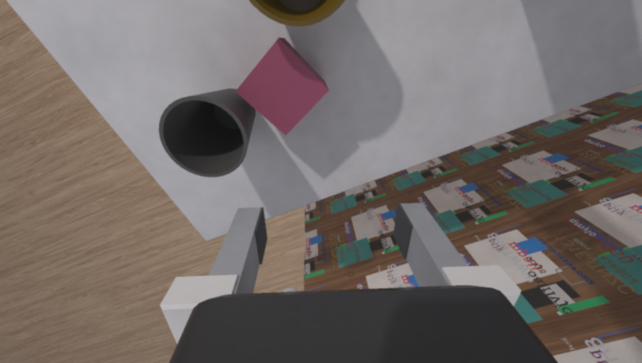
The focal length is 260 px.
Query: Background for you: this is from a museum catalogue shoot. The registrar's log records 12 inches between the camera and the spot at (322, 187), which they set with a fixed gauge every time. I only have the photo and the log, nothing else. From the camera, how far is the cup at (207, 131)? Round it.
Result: Approx. 9 inches
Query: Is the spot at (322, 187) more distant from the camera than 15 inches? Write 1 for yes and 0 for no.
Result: 0
